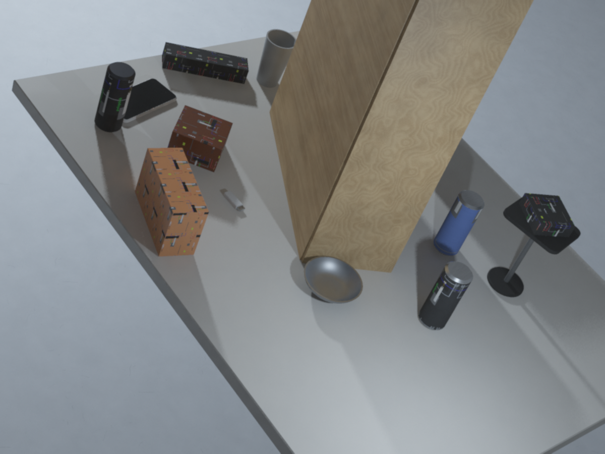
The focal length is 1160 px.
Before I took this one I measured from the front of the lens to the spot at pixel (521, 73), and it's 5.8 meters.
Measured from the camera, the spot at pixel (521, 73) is 5.8 meters away.
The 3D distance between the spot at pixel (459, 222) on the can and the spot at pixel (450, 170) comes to 0.37 meters.
